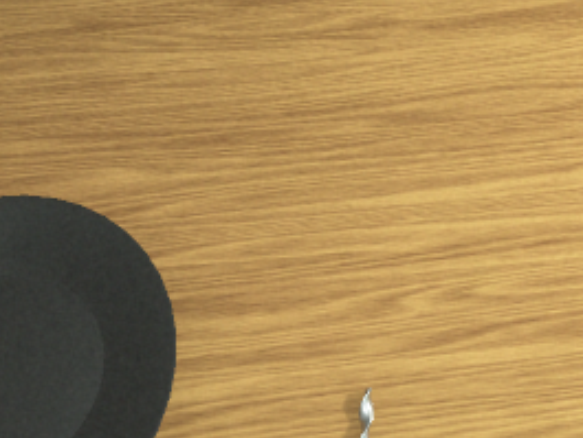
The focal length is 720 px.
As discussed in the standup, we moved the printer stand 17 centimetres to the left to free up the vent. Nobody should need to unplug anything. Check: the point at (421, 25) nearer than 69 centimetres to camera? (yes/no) yes
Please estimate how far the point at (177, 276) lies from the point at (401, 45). 25 centimetres
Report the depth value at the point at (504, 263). 48 centimetres
